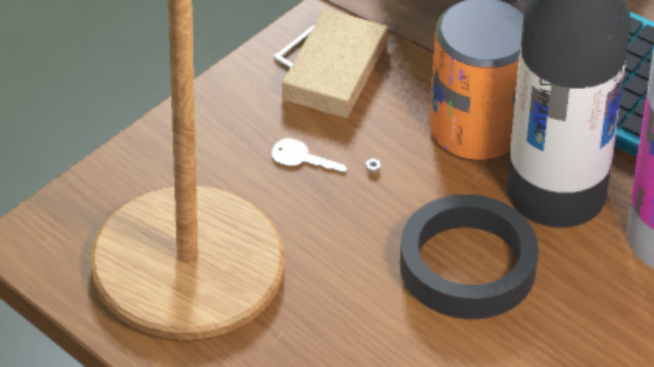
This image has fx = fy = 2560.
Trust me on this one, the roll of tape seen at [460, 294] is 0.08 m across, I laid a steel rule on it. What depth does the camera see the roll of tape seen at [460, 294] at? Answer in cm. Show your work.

True size = 8.0 cm (from the question)
Edges: (400, 256), (536, 256)
Apparent size = 536 - 400 = 136 px
Depth = focal length * true size / apparent size = 2560 * 8.0 / 136 = 150.6 cm
